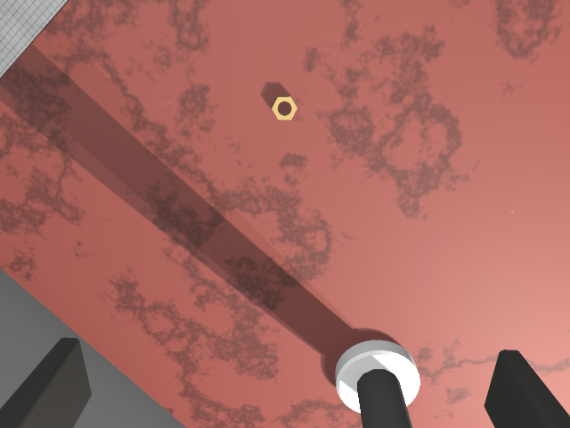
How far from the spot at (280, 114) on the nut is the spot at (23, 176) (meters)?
0.257 m
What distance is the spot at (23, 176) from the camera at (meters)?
0.406 m
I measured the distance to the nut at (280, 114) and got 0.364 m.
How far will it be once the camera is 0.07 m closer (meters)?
0.294 m
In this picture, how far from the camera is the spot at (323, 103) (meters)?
0.369 m
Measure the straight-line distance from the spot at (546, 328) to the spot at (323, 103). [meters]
0.331 m
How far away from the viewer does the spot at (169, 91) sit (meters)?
0.371 m
